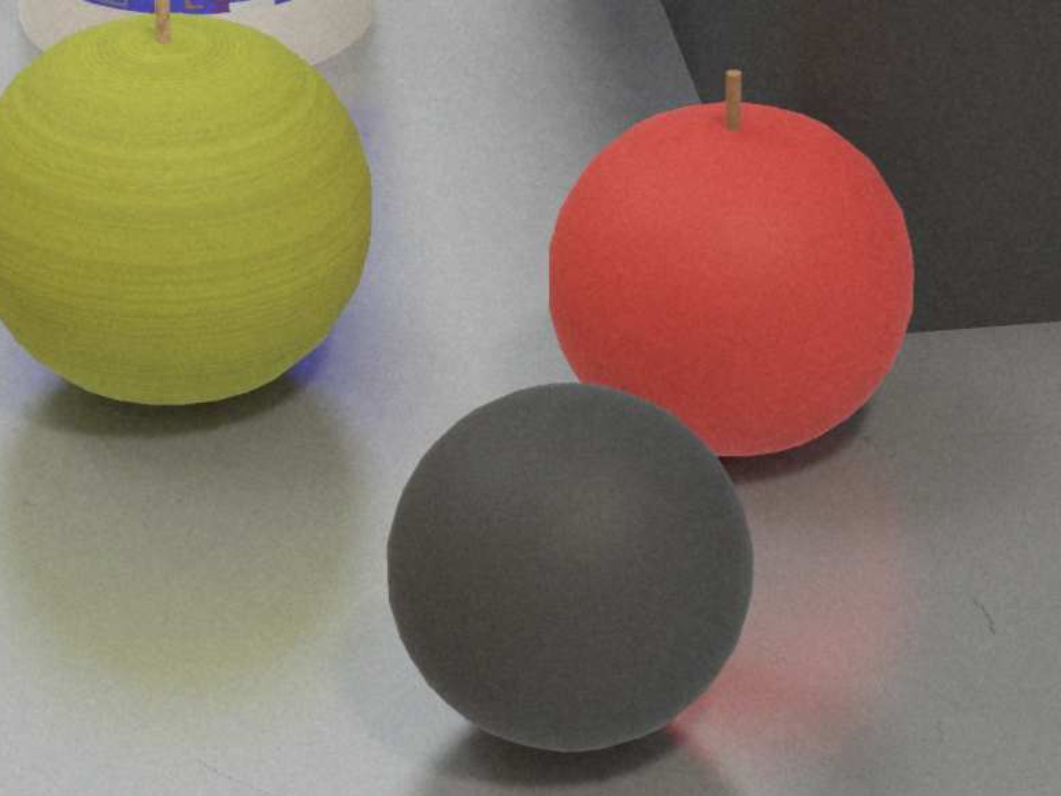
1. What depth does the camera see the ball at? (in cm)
90.3
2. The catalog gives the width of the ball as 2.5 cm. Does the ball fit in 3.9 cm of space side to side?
Yes
